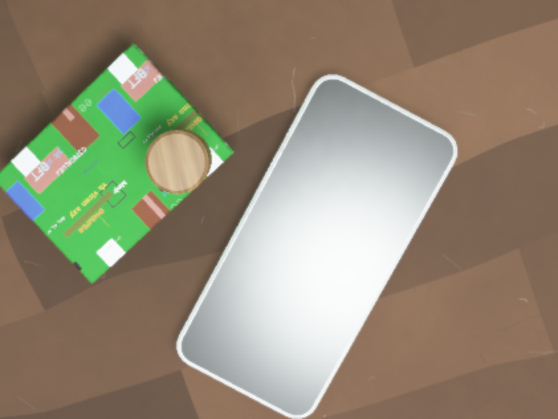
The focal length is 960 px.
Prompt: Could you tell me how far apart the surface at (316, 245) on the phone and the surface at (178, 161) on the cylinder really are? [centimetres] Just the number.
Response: 10.2

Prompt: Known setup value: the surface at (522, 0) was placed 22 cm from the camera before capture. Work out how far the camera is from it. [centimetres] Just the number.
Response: 22

